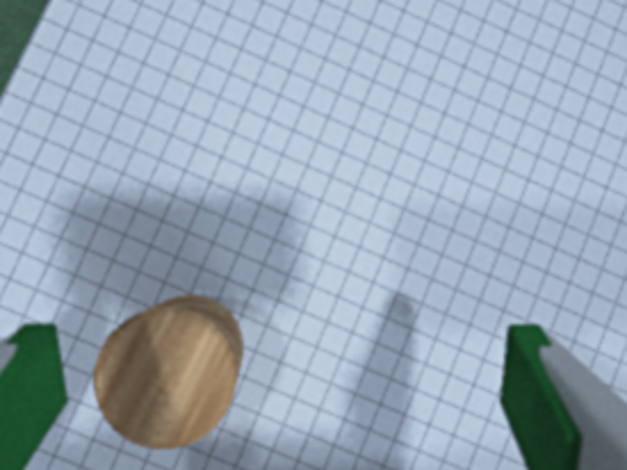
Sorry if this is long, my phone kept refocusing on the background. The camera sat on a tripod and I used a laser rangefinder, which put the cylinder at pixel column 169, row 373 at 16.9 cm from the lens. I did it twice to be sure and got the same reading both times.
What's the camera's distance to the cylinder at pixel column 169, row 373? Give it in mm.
169
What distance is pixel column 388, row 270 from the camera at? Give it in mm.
227
